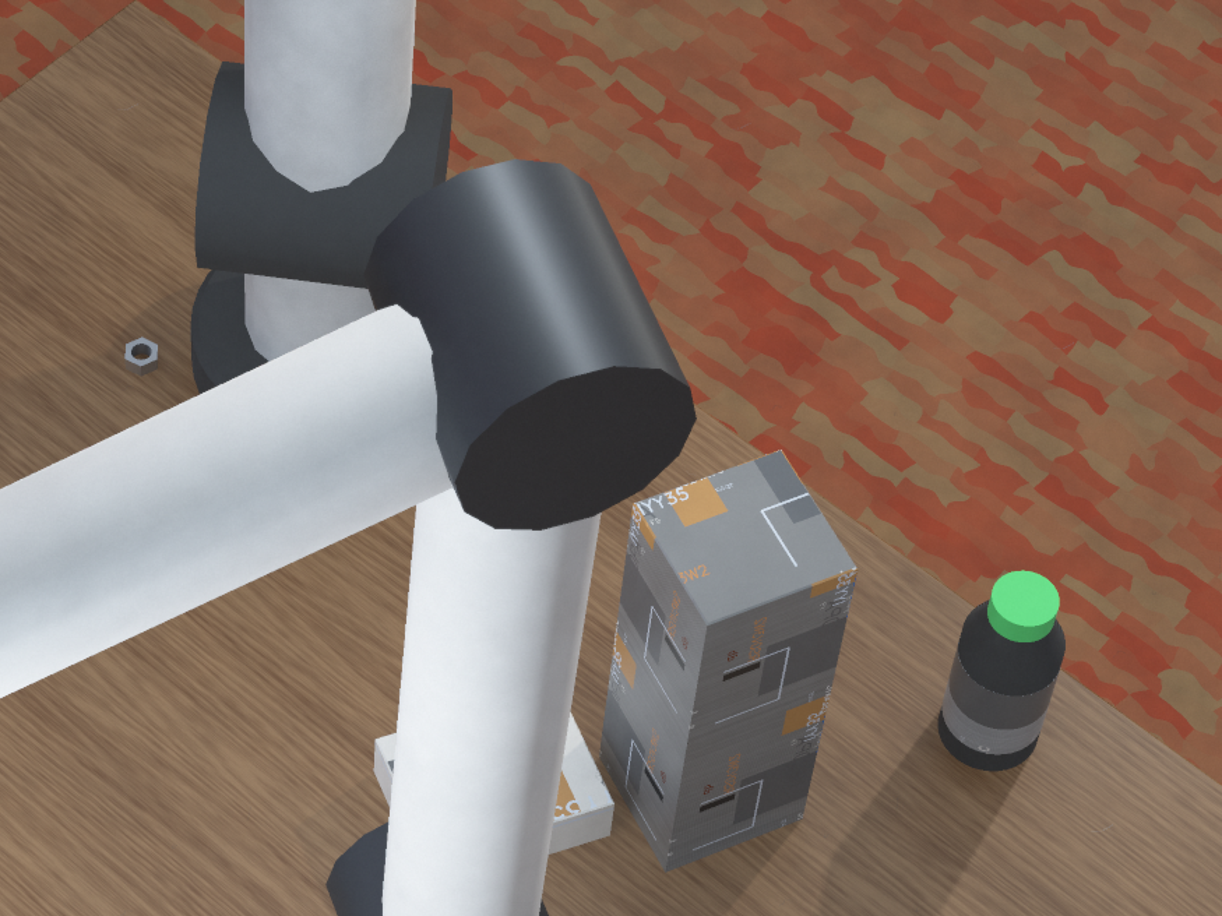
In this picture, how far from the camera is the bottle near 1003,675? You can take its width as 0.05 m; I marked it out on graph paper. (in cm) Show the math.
Real size ≈ 5.0 cm, as given
Edge pixels: (955, 655), (1054, 685)
Apparent size = √((1054 - 955)² + (685 - 655)²) = 103 px
Focal length ≈ 3810 px
Distance from the camera = focal length × real size / apparent size = 3810 × 5.0 / 103 = 185.0 cm
